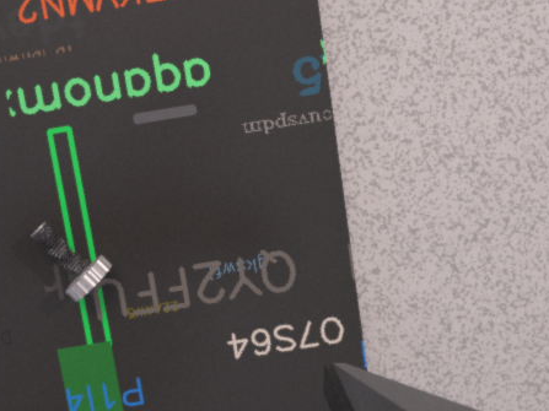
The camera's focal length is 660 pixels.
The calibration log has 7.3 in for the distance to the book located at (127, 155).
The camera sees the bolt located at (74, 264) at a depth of 7.1 in.
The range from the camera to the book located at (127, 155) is 7.3 in.
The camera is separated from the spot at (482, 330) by 9.1 in.
